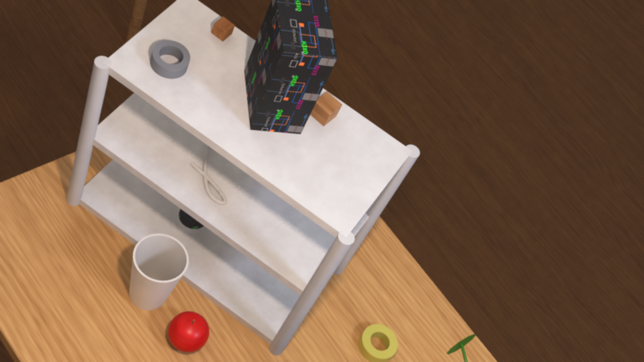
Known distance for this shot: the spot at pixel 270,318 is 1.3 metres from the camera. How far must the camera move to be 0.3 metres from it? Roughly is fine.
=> 1 metre.
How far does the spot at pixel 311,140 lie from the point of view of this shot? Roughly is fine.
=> About 1.1 metres.
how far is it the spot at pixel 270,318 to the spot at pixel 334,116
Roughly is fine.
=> About 0.3 metres.
